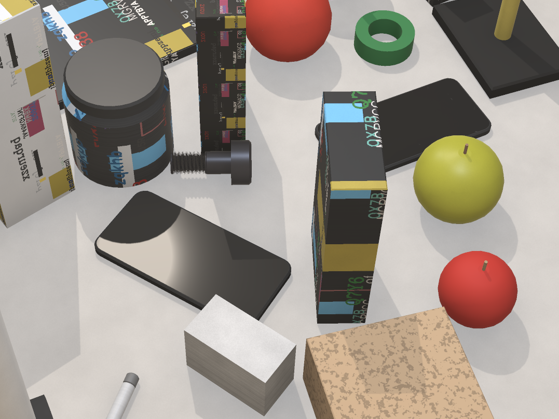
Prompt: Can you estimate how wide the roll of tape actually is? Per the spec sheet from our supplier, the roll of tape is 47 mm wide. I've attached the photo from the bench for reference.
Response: 47 mm

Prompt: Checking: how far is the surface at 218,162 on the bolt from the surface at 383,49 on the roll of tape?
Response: approx. 177 mm

